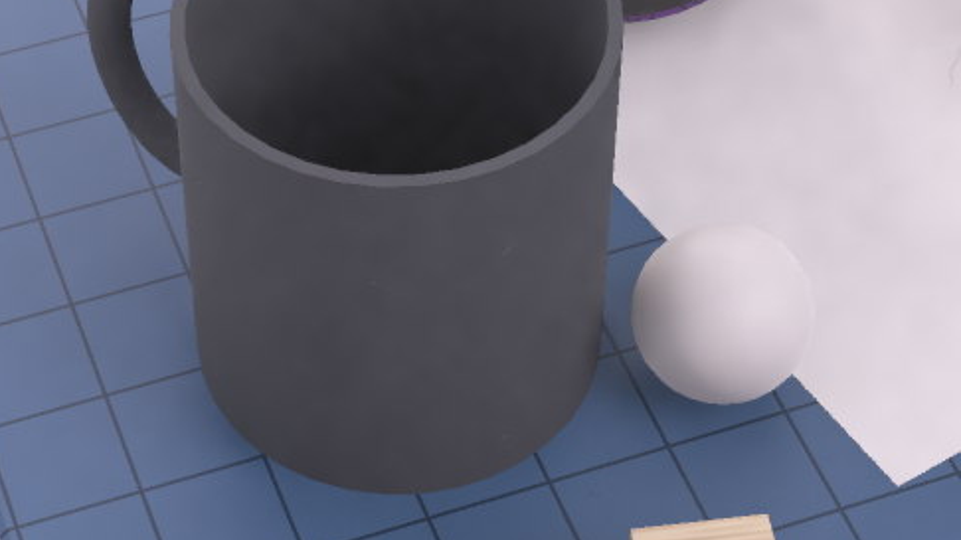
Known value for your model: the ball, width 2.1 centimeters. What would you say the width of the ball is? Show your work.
Actual size ~ 2.1 cm (your figure)
So the width is 2.1 cm.
